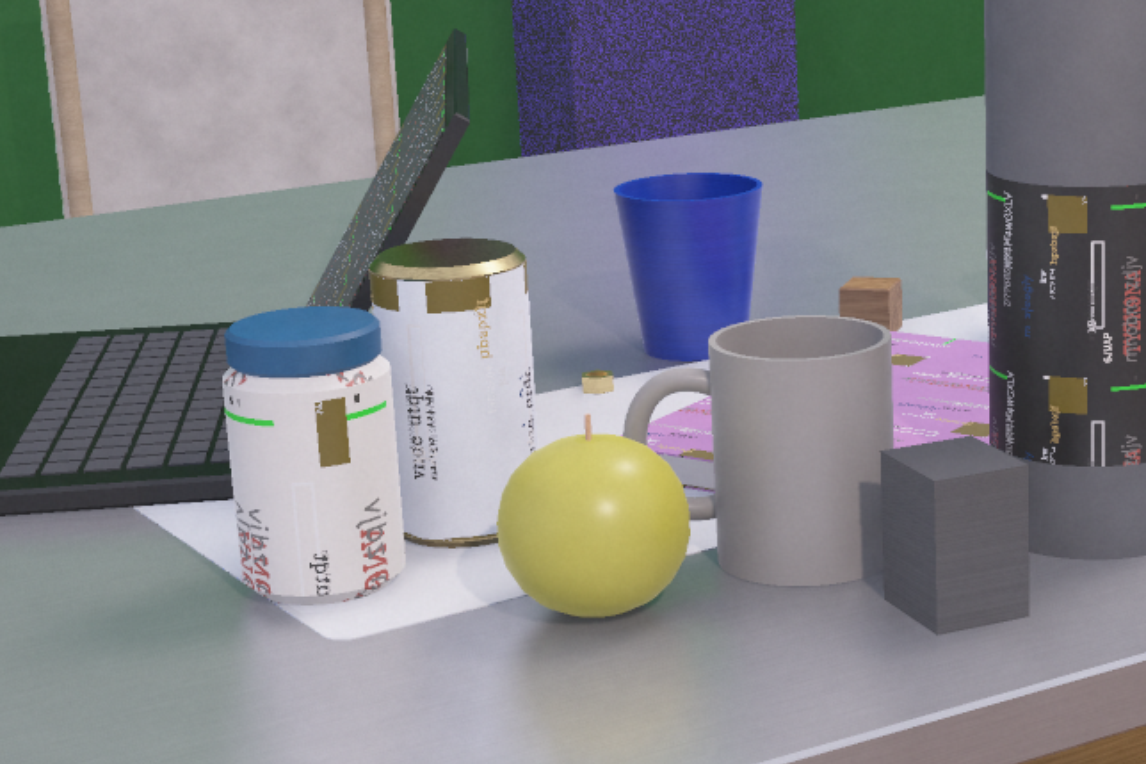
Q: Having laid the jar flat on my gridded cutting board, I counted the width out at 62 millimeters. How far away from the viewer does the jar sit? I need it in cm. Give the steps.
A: Actual span = 6.2 cm (as stated)
Edges: (230, 462), (395, 448)
Apparent span = sqrt((395 - 230)^2 + (462 - 448)^2) = 166 px
Focal length ≈ 2500 px
Distance = focal length * actual span / apparent span = 2500 * 6.2 / 166 = 93.4 cm
